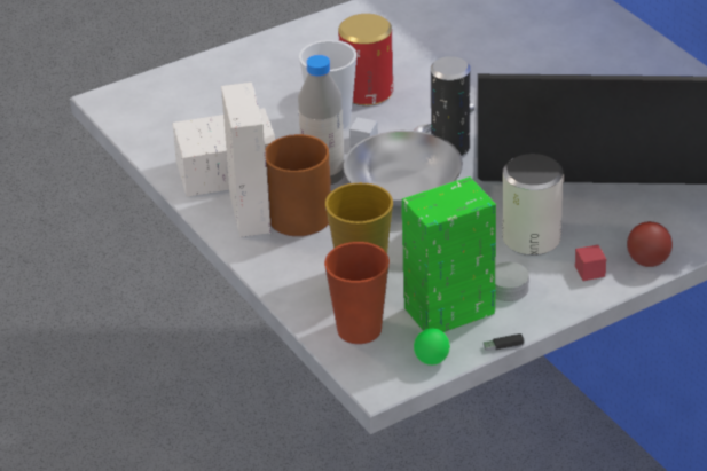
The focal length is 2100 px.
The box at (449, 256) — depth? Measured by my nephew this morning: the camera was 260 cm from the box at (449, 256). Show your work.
Distance from the camera = 260.0 cm (as stated)
So the depth is 260.0 cm.
